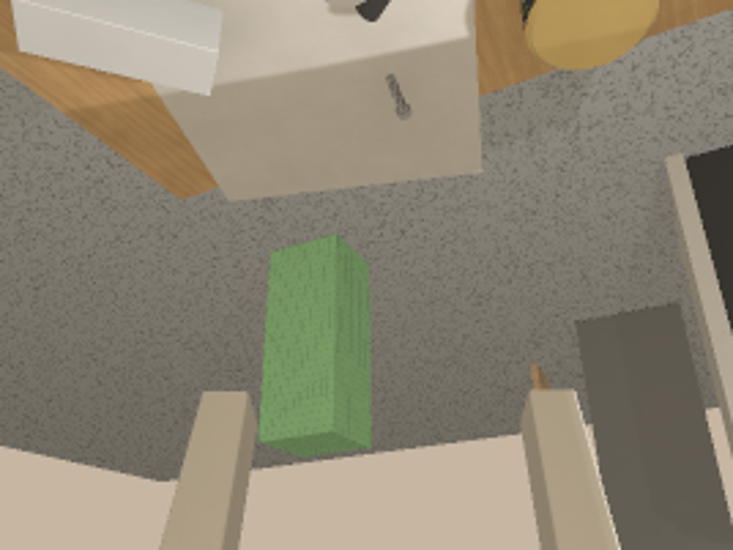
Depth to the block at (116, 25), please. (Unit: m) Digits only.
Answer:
0.428
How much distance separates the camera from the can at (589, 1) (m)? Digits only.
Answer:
0.416
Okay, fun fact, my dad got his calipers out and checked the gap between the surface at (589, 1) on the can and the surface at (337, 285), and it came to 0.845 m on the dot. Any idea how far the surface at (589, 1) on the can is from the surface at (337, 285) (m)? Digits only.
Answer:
0.845
